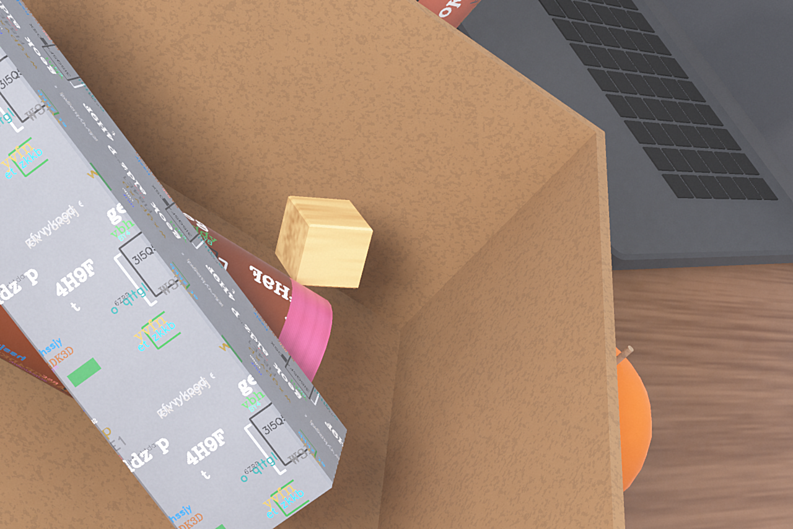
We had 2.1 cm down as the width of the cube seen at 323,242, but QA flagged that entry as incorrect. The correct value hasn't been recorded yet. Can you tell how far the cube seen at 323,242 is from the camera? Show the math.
True span ≈ 3.0 cm
Edges: (280, 232), (367, 252)
Span in pixels = √((367 − 280)² + (252 − 232)²) = 89 px
Focal length ≈ 1590 px
Distance = focal length × true span ÷ span in pixels = 1590 × 3.0 ÷ 89 = 53.6 cm
